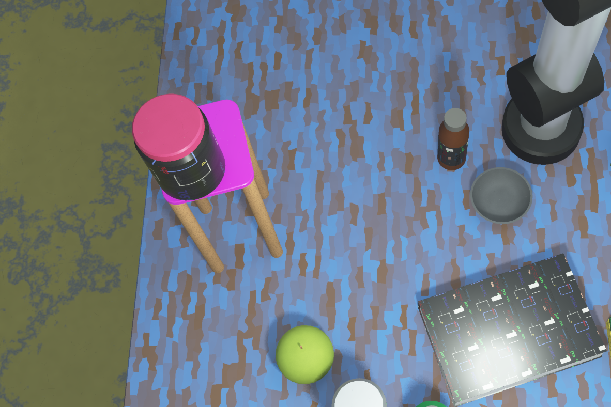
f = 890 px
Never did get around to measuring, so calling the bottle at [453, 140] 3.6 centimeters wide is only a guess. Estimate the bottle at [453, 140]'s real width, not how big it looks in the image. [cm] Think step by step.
Depth ~ 123.3 cm
Endpoints: (438, 137), (468, 140)
Size in the image = sqrt((468 - 438)**2 + (140 - 137)**2) = 30 px
Real size = depth * size in the image / focal length = 123.3 * 30 / 890 = 4.2 cm
